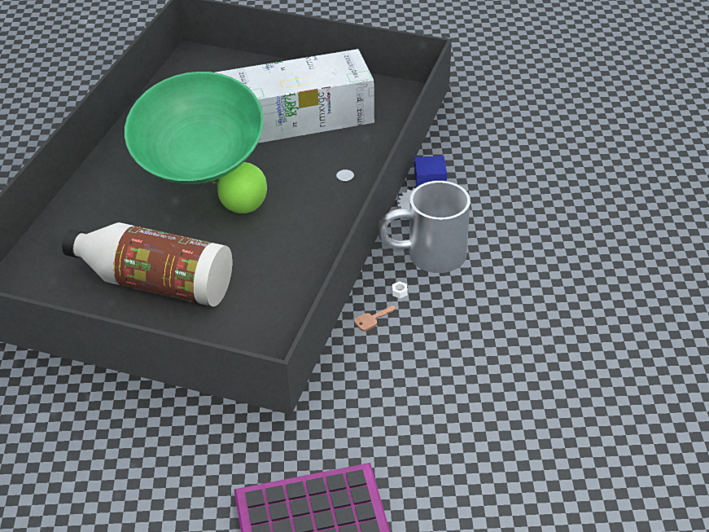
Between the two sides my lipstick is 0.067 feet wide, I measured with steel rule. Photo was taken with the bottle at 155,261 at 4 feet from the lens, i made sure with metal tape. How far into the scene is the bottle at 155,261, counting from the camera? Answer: 4 feet
